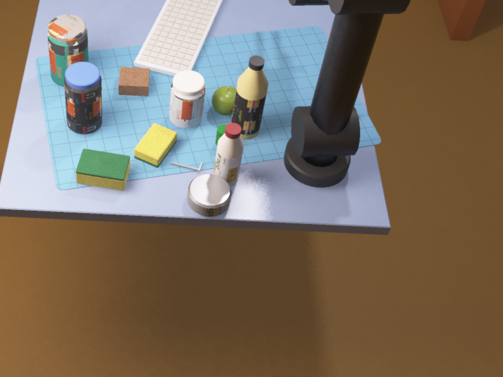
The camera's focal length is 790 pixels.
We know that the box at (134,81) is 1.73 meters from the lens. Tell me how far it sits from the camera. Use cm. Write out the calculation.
Depth ≈ 173.0 cm (given)
Answer: 173.0 cm
